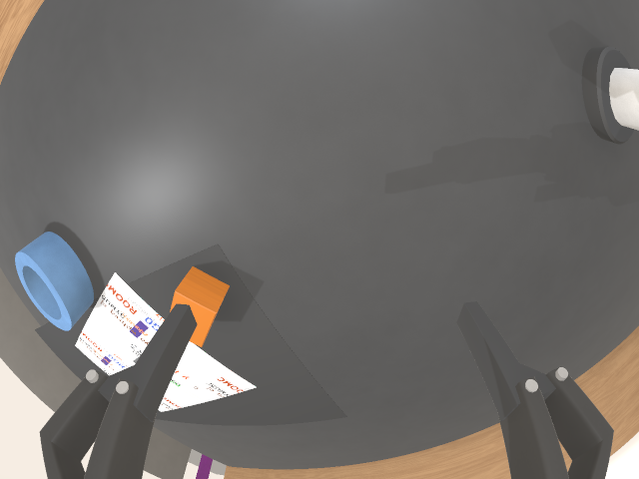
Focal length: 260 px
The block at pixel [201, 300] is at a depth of 175 mm.
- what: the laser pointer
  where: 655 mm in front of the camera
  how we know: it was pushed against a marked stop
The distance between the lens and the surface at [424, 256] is 188 mm.
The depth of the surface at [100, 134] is 145 mm.
